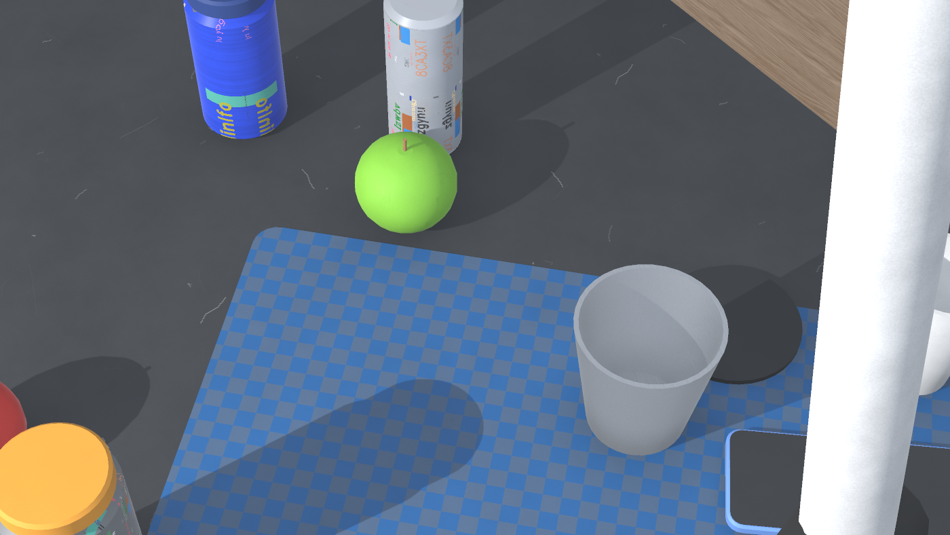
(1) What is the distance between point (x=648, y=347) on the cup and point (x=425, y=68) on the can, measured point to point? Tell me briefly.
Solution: From point (x=648, y=347) on the cup to point (x=425, y=68) on the can it is 24.1 cm.
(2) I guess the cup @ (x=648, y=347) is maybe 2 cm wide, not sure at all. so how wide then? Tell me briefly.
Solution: The true width of the cup @ (x=648, y=347) is 8.6 cm.
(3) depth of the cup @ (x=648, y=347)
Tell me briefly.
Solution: Measured from the camera, the cup @ (x=648, y=347) is 97.7 cm away.
